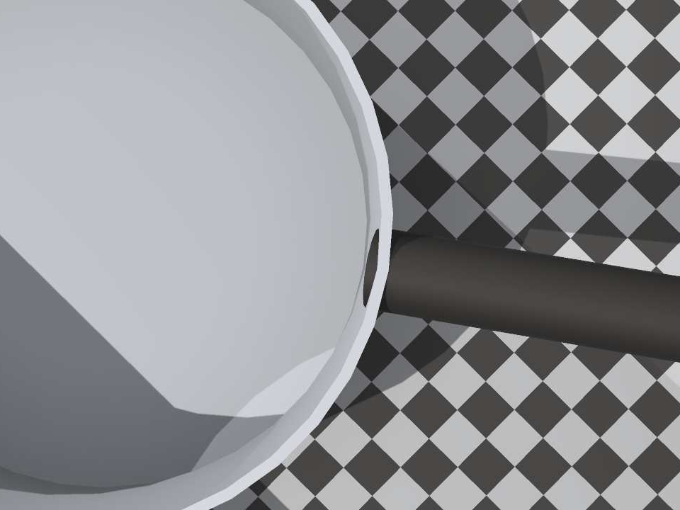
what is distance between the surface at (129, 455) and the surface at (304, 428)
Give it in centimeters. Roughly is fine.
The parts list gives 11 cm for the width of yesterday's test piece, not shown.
approx. 11 cm
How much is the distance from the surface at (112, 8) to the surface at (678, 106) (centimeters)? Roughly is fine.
approx. 17 cm
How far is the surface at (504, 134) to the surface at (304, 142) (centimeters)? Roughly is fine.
approx. 6 cm
